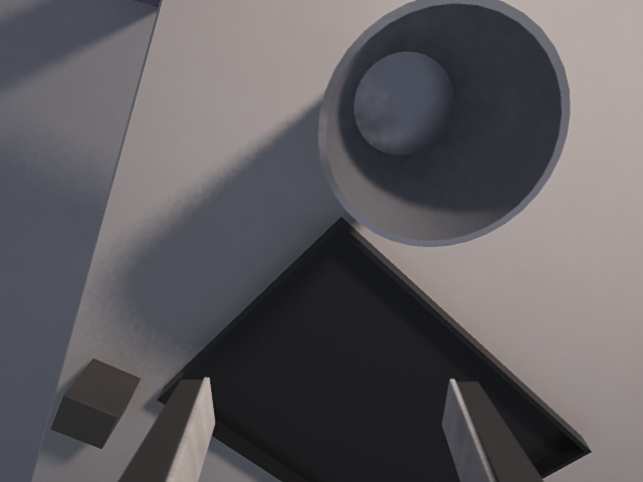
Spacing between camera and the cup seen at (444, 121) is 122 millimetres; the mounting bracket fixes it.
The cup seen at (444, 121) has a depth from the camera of 122 millimetres.
